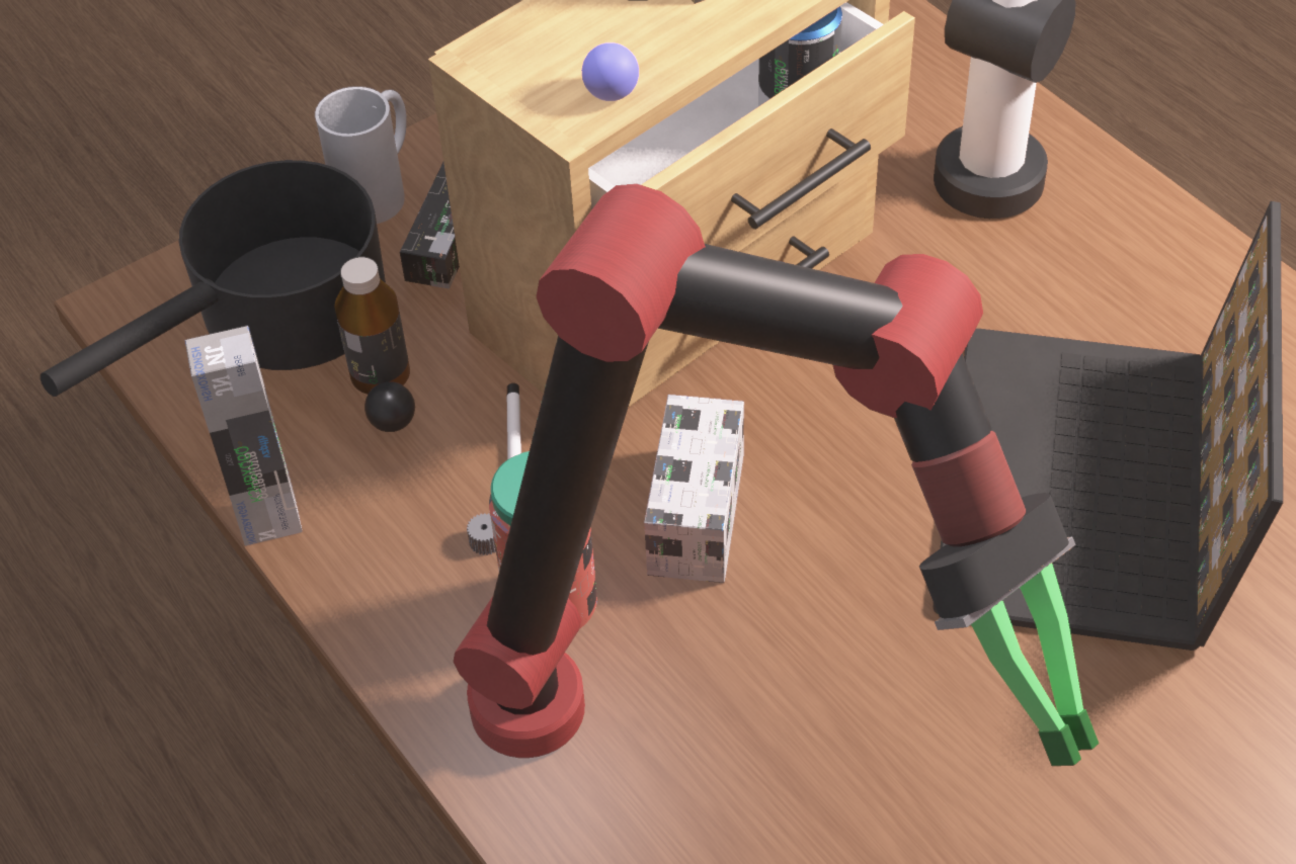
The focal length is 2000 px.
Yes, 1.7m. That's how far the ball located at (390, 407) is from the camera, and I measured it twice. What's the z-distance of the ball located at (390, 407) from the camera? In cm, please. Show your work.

Depth ≈ 170.0 cm (your figure)
Answer: 170.0 cm
